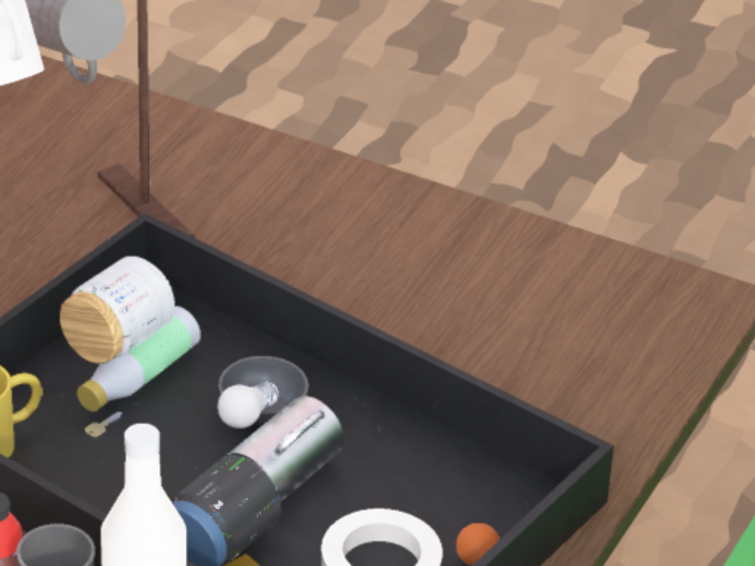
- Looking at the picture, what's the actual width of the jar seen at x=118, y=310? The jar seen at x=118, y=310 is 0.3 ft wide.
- I'll go with the given 0.3 ft.
